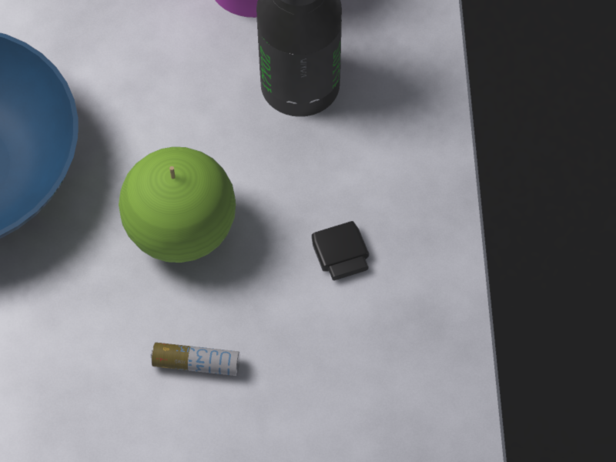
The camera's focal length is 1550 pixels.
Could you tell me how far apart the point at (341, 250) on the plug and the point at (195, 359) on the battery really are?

11.3cm

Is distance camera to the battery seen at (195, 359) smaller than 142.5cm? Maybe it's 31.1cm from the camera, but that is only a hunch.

yes

